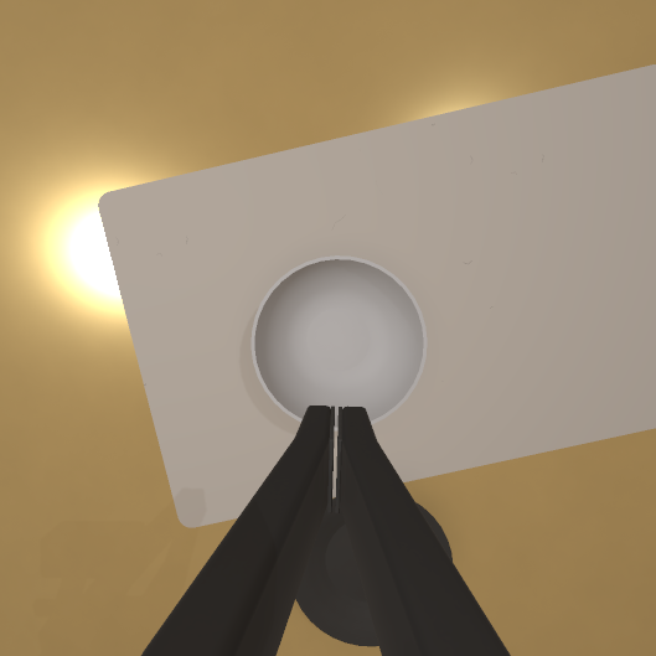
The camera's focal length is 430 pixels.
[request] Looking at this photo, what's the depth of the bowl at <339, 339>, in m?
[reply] 0.395 m
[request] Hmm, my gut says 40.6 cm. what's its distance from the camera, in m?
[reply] 0.395 m
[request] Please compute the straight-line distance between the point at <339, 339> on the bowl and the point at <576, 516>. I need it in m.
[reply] 0.281 m
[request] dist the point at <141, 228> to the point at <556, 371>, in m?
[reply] 0.4 m
